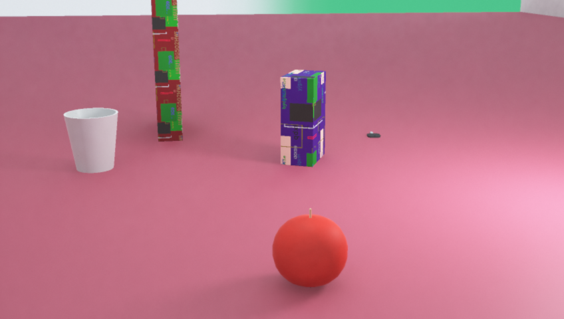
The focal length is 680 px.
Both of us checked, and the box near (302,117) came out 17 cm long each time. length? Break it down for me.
True size = 17.0 cm (given)
So the length is 17.0 cm.
